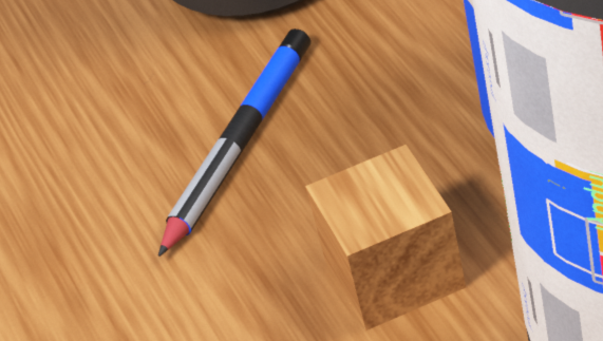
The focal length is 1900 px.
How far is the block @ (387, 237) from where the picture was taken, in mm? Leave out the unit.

457

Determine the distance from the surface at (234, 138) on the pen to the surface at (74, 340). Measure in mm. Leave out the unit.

74

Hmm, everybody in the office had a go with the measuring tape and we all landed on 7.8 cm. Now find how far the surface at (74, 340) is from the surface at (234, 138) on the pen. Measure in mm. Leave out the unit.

78

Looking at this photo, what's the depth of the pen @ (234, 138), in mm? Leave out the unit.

553

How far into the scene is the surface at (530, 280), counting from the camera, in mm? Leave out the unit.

407

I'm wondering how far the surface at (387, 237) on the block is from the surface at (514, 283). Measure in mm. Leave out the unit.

42

